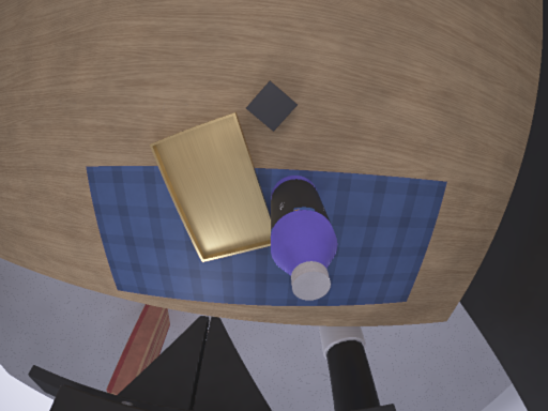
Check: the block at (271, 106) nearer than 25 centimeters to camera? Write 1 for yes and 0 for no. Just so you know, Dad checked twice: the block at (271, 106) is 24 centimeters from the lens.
1.
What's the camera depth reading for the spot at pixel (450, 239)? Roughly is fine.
34 centimeters.
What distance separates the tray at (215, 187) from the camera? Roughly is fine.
31 centimeters.
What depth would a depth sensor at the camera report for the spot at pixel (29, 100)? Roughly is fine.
25 centimeters.
